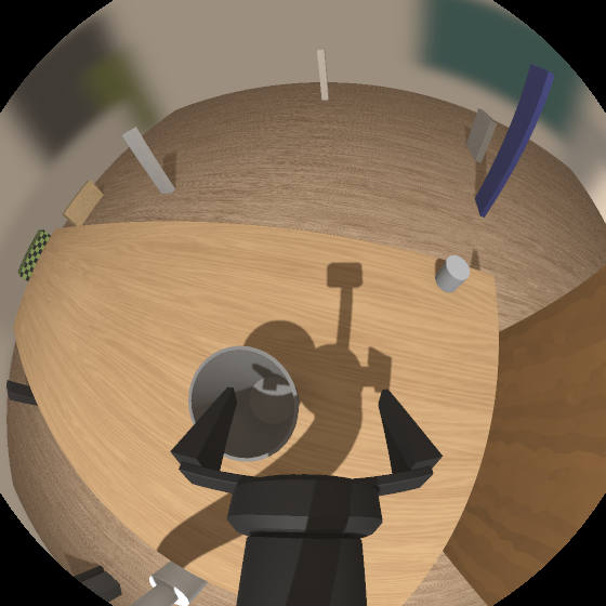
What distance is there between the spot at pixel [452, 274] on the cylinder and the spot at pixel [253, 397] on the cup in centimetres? 29.2 centimetres
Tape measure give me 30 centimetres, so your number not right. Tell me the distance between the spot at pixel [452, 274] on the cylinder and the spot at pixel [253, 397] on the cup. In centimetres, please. 30 centimetres
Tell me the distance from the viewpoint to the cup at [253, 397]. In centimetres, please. 25.2 centimetres
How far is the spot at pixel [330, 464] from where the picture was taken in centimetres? 21.4 centimetres
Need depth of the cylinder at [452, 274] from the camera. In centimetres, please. 24.5 centimetres
